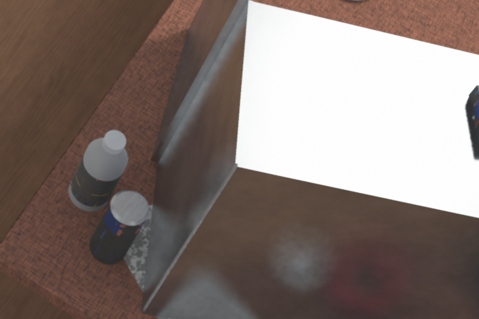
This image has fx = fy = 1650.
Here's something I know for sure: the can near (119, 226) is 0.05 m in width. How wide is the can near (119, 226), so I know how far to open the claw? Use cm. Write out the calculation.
Real size ~ 5.0 cm (given)
There's nothing to calculate: the width is 5.0 cm.
